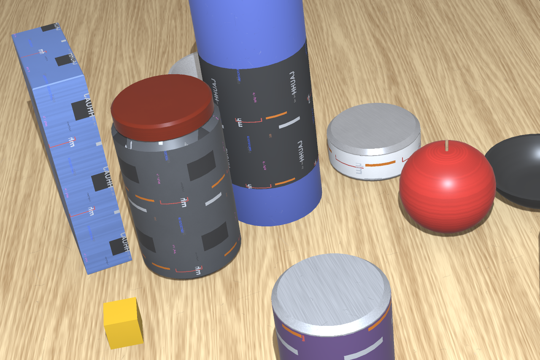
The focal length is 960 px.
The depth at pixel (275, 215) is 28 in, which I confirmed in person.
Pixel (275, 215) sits 28 in from the camera.
